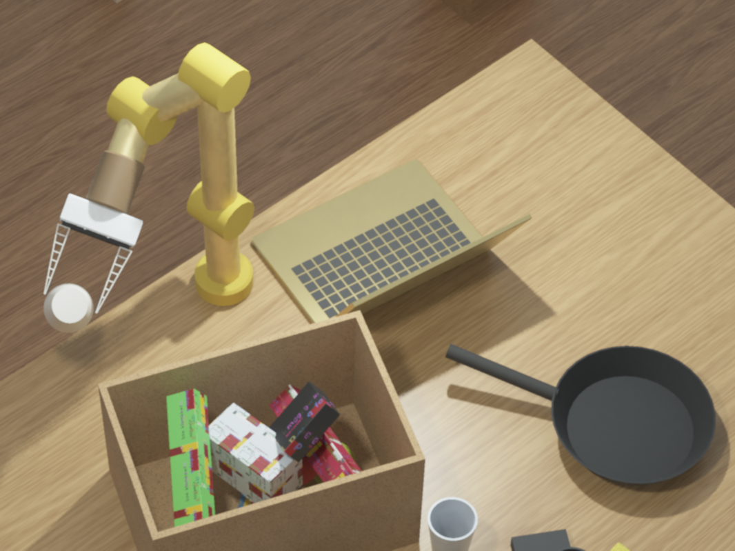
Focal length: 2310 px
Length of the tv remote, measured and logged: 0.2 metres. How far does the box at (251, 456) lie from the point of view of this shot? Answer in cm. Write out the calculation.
Physical span ≈ 14.9 cm
Edge pixels: (209, 426), (295, 490)
Span in pixels = √((295 − 209)² + (490 − 426)²) = 107 px
Depth = focal length × physical span / span in pixels = 2310 × 14.9 / 107 = 321.7 cm
